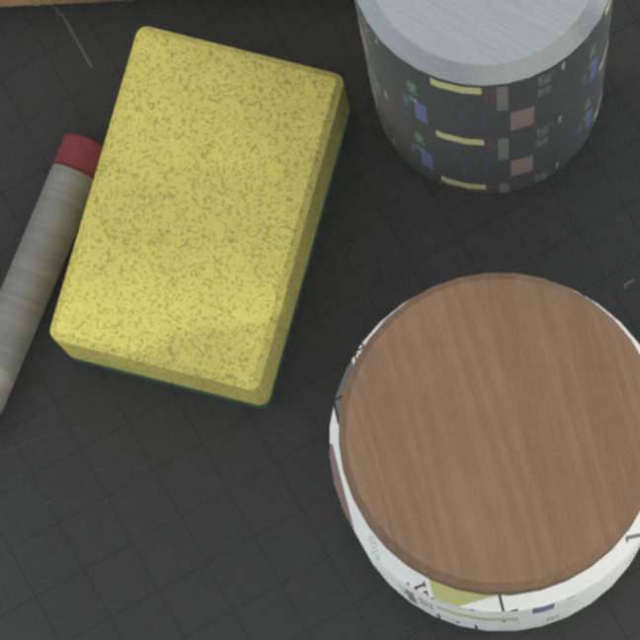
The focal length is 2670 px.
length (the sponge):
9cm
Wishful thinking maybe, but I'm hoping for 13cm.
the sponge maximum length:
9cm
